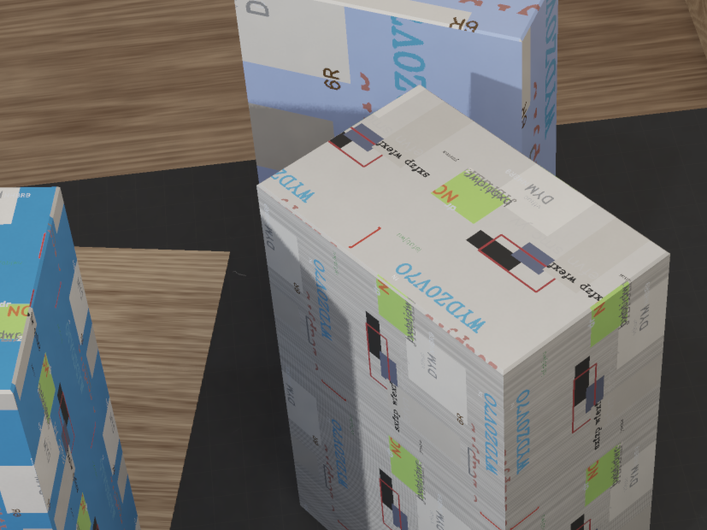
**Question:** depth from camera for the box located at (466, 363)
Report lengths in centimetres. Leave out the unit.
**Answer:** 52.9

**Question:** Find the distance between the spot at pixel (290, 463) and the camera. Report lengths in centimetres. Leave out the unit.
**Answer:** 70

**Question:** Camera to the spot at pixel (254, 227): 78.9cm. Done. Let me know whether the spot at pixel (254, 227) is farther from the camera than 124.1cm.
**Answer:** nope

